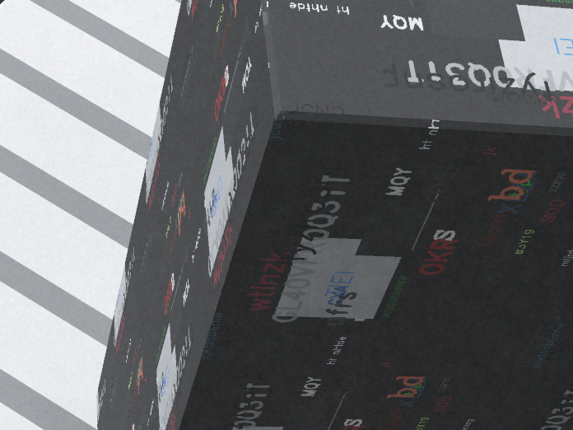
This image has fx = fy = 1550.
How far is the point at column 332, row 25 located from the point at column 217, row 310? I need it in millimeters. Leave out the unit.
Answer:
49
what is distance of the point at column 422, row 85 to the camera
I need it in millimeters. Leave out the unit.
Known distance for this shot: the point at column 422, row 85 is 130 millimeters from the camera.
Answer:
130
